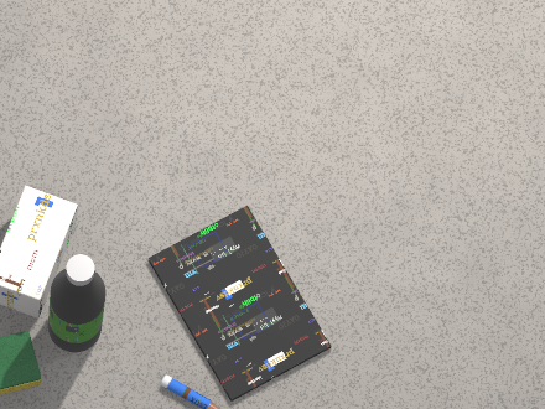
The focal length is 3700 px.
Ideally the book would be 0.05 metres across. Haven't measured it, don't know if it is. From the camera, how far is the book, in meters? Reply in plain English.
Looks like 4.13 metres.
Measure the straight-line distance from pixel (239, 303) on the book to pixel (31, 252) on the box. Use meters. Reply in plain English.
Approximately 0.25 metres.
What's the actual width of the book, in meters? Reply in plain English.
Something like 0.13 metres.
